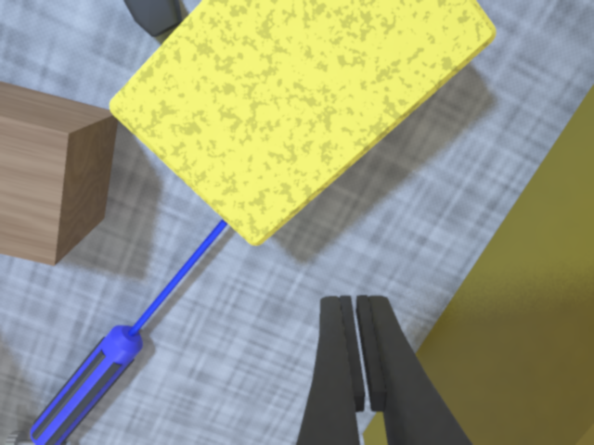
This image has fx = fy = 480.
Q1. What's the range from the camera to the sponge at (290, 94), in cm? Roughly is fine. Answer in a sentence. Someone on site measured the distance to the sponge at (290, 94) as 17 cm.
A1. The camera is 17 cm from the sponge at (290, 94).

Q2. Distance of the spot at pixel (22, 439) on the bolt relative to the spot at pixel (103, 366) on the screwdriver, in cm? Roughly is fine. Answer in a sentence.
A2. I get 9 cm.

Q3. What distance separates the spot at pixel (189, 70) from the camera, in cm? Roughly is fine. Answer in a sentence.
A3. That's 17 cm.

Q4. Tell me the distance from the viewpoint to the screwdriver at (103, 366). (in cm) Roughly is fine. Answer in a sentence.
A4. That's 25 cm.

